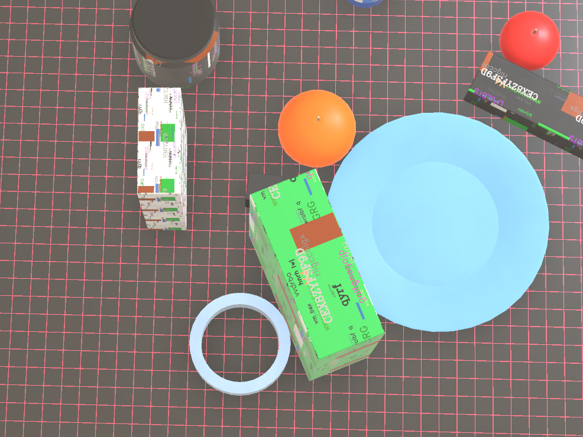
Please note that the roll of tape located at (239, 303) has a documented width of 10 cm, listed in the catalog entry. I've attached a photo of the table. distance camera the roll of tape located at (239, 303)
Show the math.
True span = 10.0 cm (from the question)
Edges: (204, 379), (276, 308)
Span in pixels = sqrt((276 - 204)^2 + (379 - 308)^2) = 101 px
Focal length ≈ 1650 px
Distance from the camera = focal length * true span / span in pixels = 1650 * 10.0 / 101 = 163.4 cm
